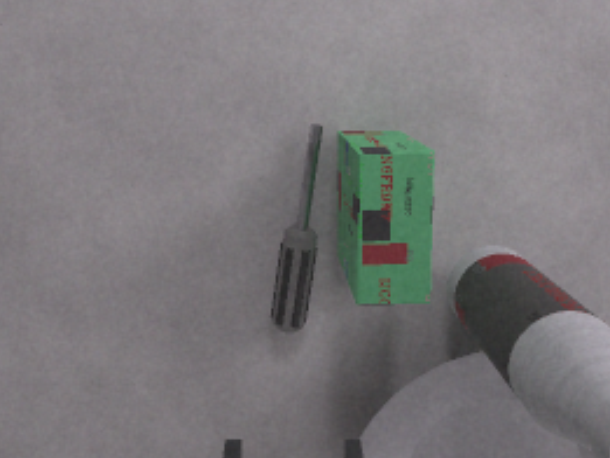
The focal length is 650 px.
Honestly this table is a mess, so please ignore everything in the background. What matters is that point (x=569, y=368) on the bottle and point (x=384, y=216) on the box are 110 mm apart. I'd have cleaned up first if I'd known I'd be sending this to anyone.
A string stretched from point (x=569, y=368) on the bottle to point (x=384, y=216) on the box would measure 110 mm.
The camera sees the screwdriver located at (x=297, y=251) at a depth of 412 mm.
